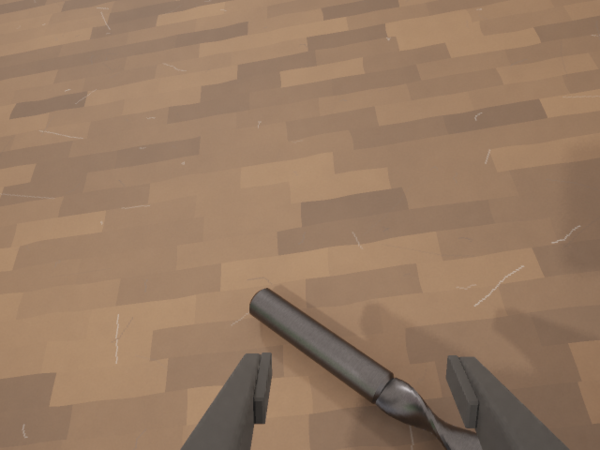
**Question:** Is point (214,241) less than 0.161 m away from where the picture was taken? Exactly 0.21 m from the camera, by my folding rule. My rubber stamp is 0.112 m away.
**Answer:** no

